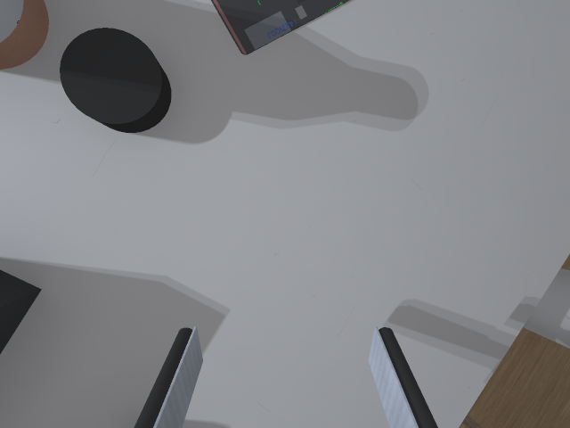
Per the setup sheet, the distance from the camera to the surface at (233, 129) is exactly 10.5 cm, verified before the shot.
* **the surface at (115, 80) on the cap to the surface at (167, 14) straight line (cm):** 3.7
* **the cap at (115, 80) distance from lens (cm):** 8.6
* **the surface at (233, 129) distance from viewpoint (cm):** 10.5
